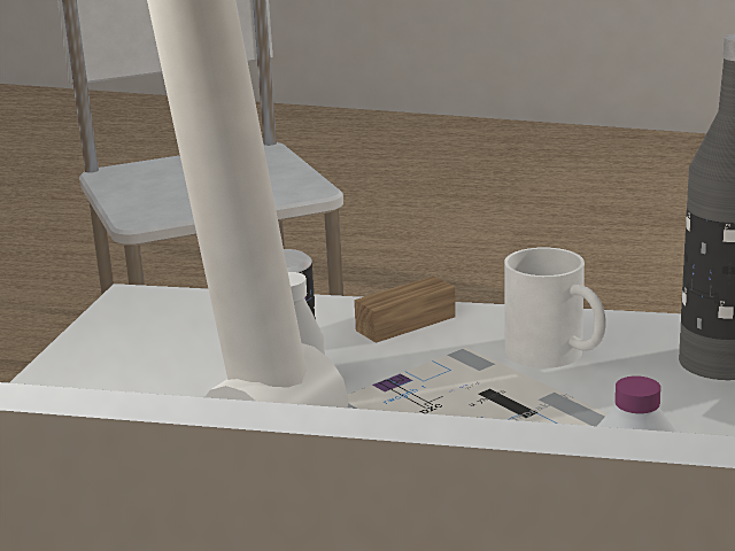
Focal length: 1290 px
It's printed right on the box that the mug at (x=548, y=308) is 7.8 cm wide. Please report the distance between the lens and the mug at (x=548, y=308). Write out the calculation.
Actual span ≈ 7.8 cm (as stated)
Opposite edges: (505, 309), (602, 306)
Apparent span = √((602 − 505)² + (309 − 306)²) = 97 px
Depth = focal length × actual span ÷ apparent span = 1290 × 7.8 ÷ 97 = 103.7 cm
